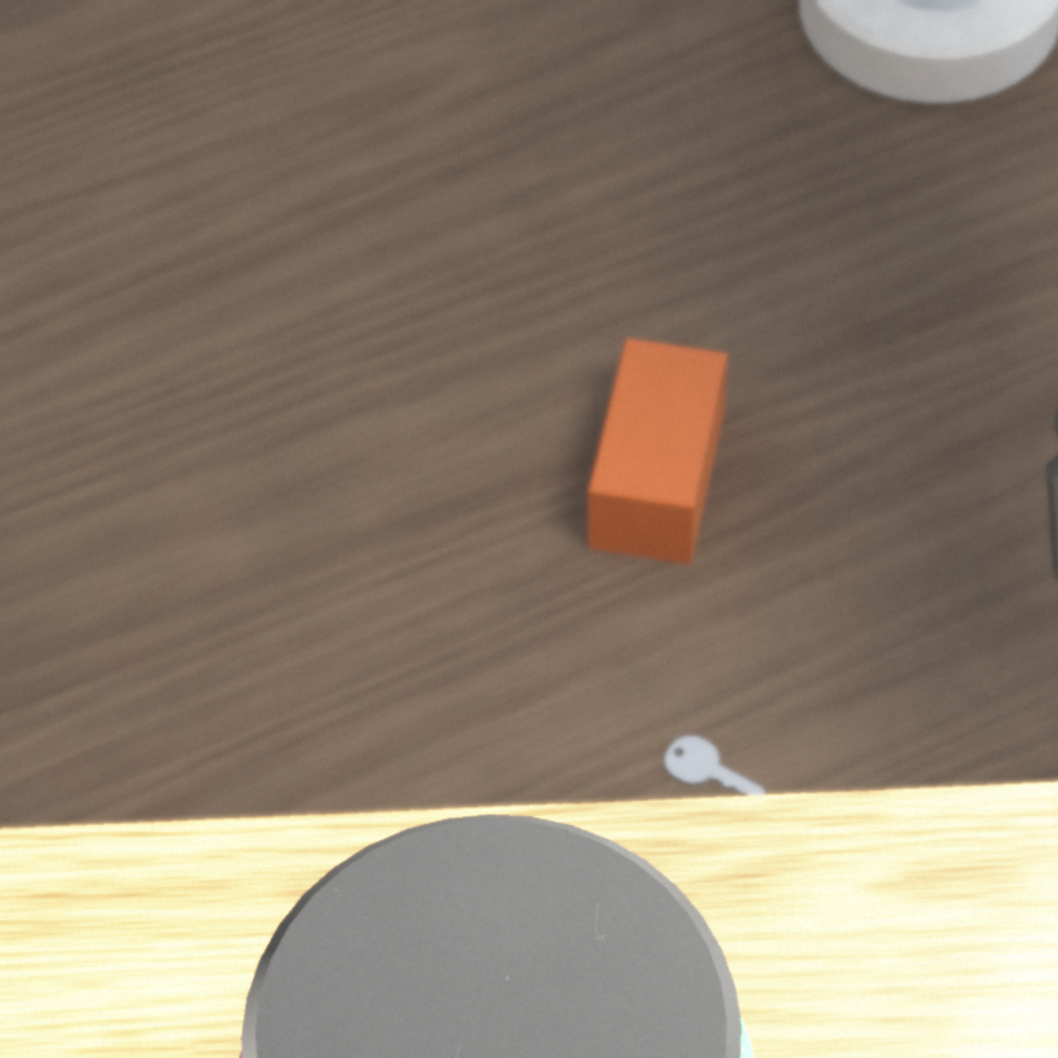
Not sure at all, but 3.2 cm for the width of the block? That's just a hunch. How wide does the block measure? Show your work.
Depth ≈ 120.6 cm
Opposite edges: (601, 438), (711, 462)
Size in pixels = √((711 - 601)² + (462 - 438)²) = 113 px
Focal length ≈ 3110 px
True size = depth · size in pixels / focal length = 120.6 · 113 / 3110 = 4.4 cm
